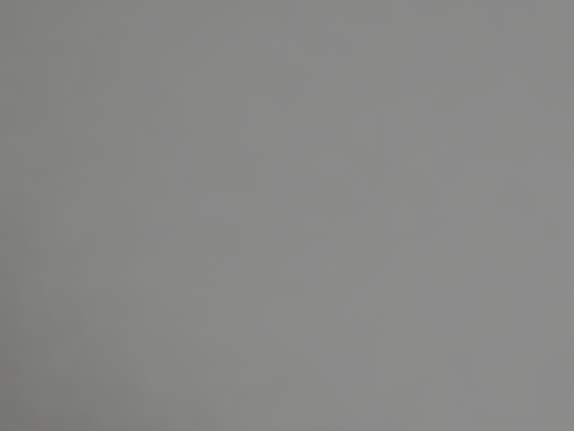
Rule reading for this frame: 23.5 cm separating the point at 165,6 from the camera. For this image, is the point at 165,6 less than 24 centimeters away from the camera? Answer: Yes.
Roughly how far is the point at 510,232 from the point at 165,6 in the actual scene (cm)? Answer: 11 centimeters.
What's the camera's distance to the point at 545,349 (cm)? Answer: 22.4 centimeters.
